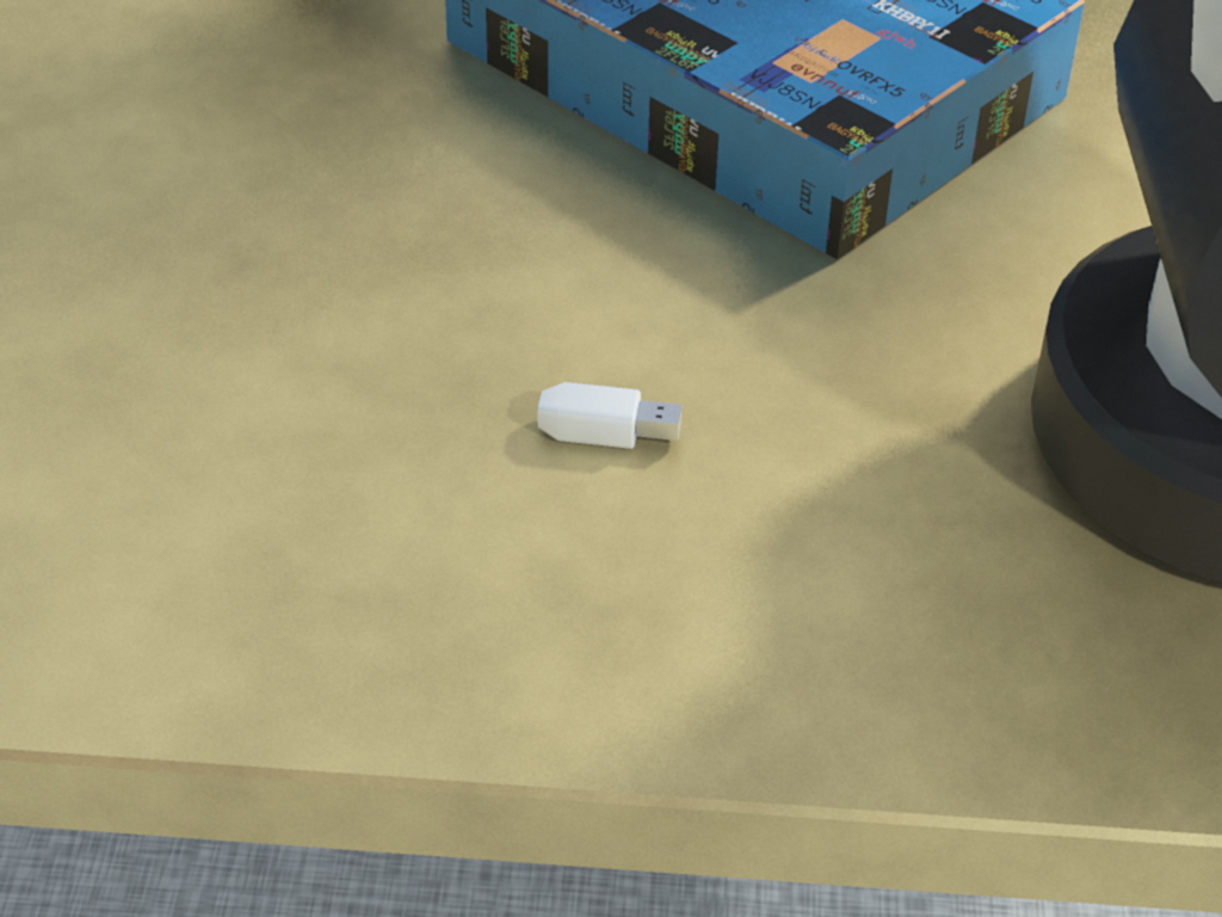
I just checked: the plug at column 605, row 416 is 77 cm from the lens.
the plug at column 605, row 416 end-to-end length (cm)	5
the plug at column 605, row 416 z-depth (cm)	77
